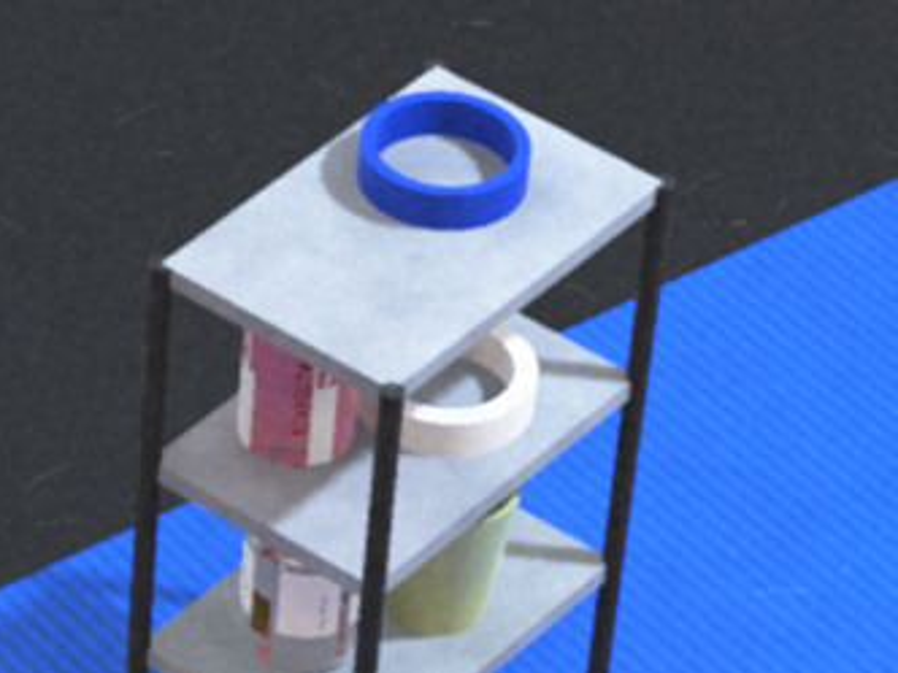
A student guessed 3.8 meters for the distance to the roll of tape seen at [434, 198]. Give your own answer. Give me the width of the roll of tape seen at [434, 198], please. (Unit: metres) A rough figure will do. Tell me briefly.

0.1 meters wide.

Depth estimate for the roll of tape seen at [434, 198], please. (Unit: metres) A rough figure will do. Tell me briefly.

Its depth is about 2.9 meters.

